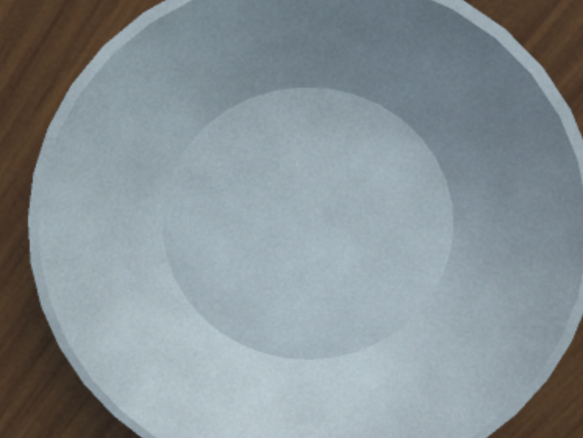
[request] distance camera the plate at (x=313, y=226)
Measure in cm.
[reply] 22.2 centimeters
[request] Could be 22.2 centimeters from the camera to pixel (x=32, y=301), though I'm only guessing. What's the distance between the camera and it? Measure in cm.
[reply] 23.6 centimeters
